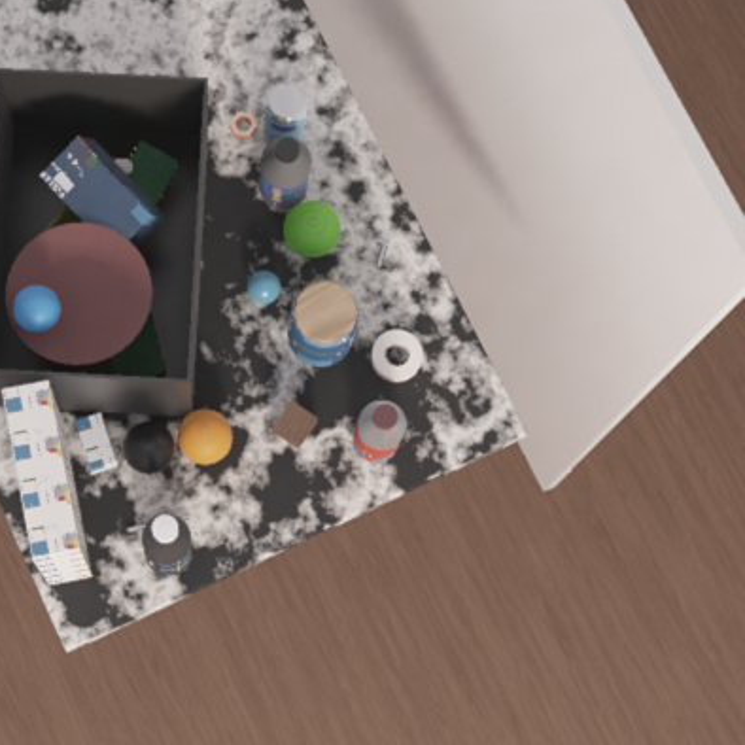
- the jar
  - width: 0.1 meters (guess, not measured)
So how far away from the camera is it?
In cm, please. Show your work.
Actual size ≈ 7.8 cm
Edges: (291, 314), (353, 332)
Size in pixels = √((353 - 291)² + (332 - 314)²) = 65 px
Focal length ≈ 2240 px
Depth = focal length · actual size / size in pixels = 2240 · 7.8 / 65 = 268.8 cm
